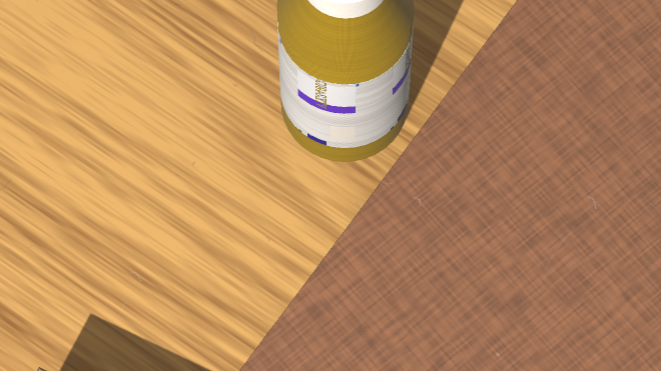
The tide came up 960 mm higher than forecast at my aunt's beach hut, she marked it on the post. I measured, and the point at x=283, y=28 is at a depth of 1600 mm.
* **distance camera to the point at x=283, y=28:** 1600 mm
